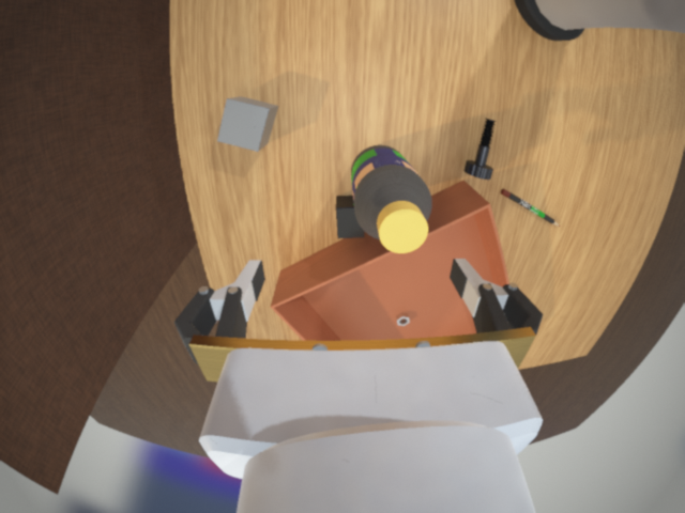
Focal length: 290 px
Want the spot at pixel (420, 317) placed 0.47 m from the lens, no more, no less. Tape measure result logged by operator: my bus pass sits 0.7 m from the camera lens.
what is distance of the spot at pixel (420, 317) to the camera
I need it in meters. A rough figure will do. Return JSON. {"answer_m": 0.38}
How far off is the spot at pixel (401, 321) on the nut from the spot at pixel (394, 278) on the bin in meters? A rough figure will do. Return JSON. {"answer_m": 0.07}
